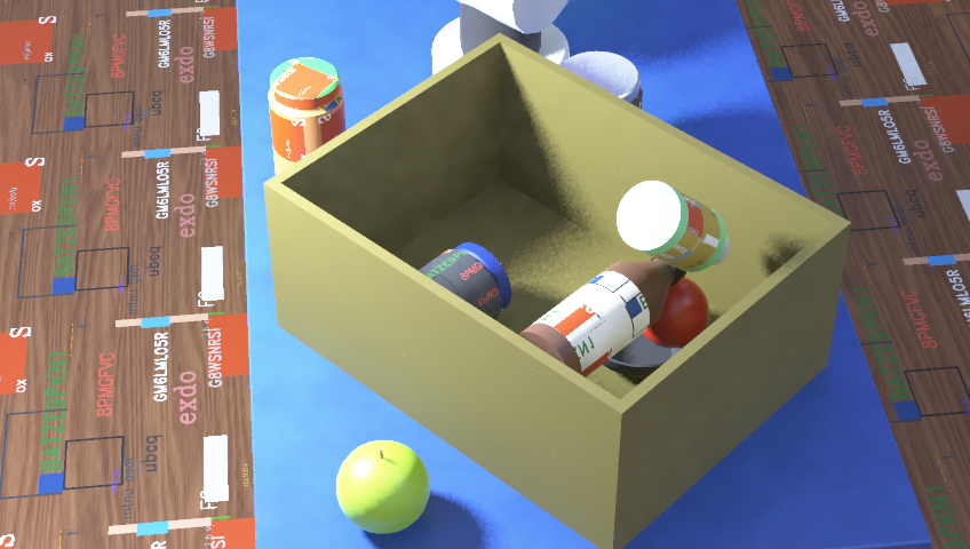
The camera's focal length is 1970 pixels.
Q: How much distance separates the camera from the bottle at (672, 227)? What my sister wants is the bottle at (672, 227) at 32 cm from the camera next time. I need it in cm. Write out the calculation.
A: True size ≈ 5.6 cm
Edge pixels: (659, 258), (689, 197)
Size in the image = √((689 − 659)² + (258 − 197)²) = 68 px
Distance from the camera = focal length × true size ÷ size in the image = 1970 × 5.6 ÷ 68 = 162.2 cm
